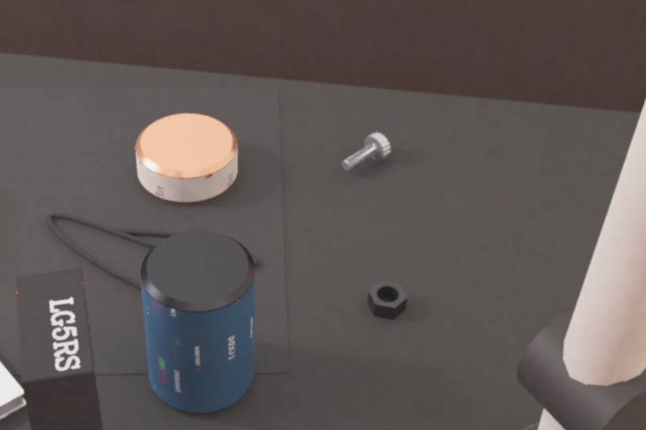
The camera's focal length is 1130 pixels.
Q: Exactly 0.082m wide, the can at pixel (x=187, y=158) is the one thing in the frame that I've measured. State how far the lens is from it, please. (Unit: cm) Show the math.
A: True size = 8.2 cm (as stated)
Opposite edges: (137, 158), (237, 158)
Size in pixels = 237 - 137 = 100 px
Depth = focal length * true size / size in pixels = 1130 * 8.2 / 100 = 92.7 cm
